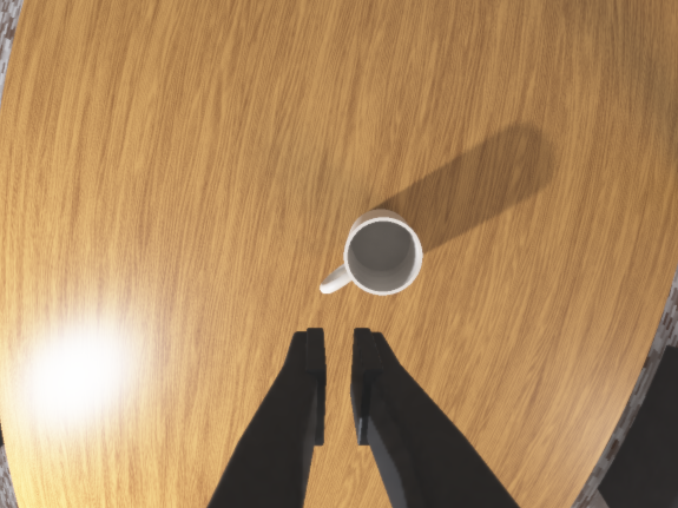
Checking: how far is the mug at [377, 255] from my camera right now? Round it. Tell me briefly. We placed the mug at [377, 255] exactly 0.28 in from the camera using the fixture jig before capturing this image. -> 0.28 in can't be right. It looks like about 18 in.
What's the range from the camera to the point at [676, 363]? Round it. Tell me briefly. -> 50 in, roughly.
